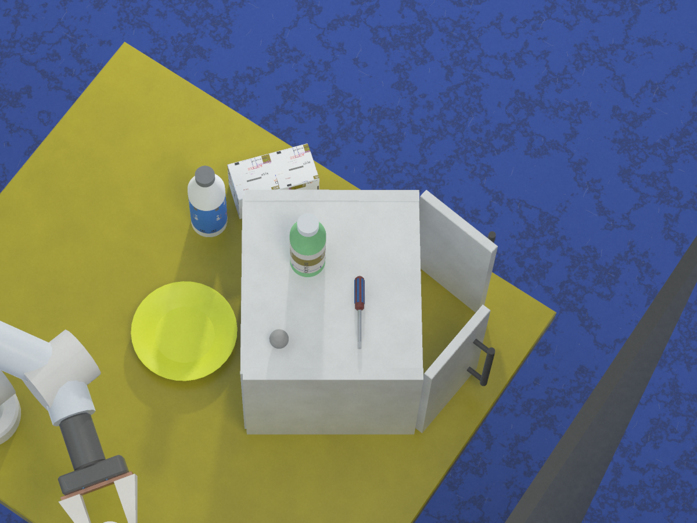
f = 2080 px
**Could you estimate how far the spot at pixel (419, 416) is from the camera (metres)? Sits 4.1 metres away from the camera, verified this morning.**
4.1 metres.

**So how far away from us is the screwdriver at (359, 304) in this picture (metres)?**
3.9 metres.

